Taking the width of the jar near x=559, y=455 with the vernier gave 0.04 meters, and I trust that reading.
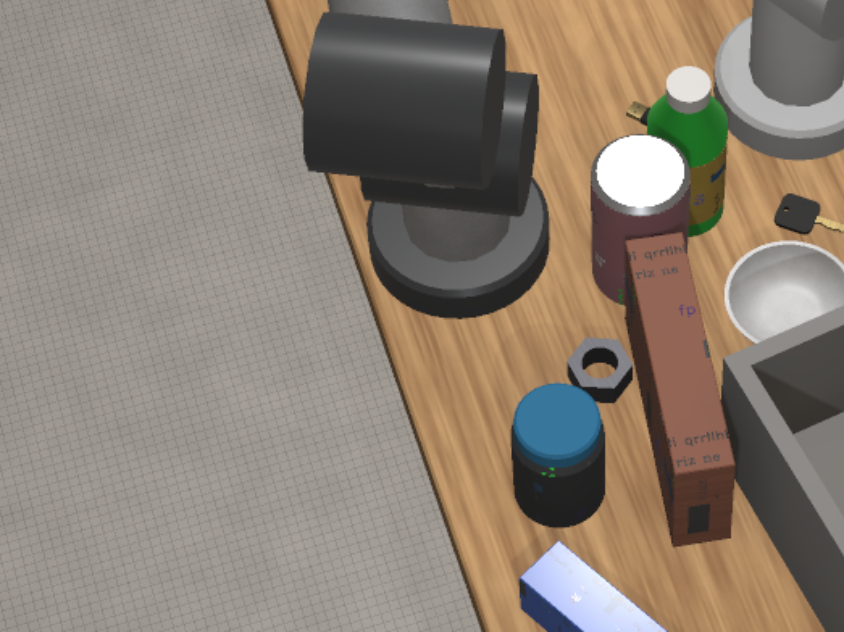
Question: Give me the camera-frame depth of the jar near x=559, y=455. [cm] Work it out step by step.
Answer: Physical size = 4.0 cm (as stated)
Opposite edges: (512, 456), (604, 456)
Apparent size = 604 - 512 = 92 px
Focal length ≈ 2860 px
Distance = focal length · physical size / apparent size = 2860 · 4.0 / 92 = 124.3 cm
